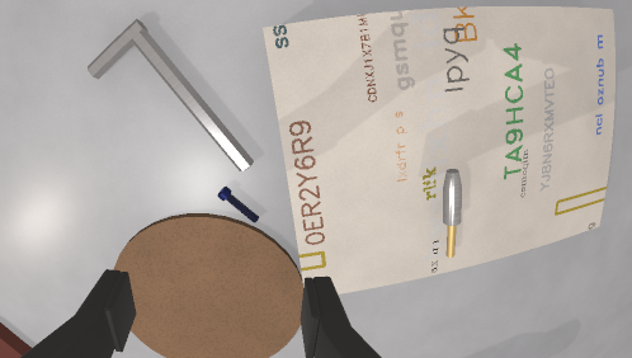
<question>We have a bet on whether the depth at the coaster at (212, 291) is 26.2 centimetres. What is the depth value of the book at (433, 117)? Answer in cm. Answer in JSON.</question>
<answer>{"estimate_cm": 14.9}</answer>
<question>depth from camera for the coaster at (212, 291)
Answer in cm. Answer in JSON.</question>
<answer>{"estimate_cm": 18.7}</answer>
